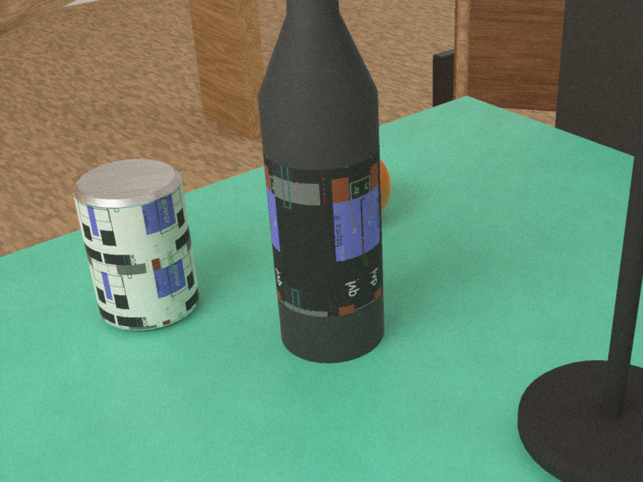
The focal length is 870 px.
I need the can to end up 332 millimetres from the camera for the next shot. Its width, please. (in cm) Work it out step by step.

Depth ≈ 62.7 cm
Edges: (87, 256), (189, 233)
Size in the image = √((189 − 87)² + (256 − 233)²) = 105 px
Actual size = depth × size in the image ÷ focal length = 62.7 × 105 ÷ 870 = 7.6 cm
